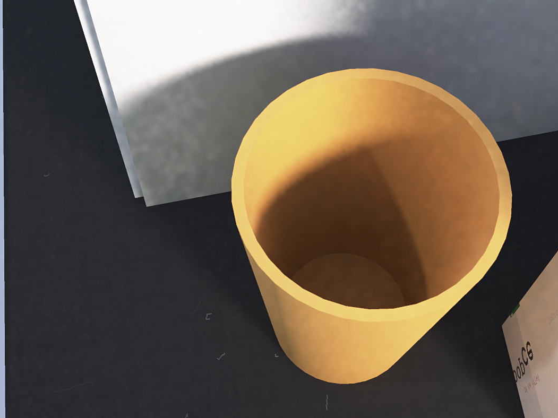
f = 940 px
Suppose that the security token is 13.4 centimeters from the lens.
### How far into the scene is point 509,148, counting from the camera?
34.7 centimeters

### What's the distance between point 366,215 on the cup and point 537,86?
7.4 centimeters

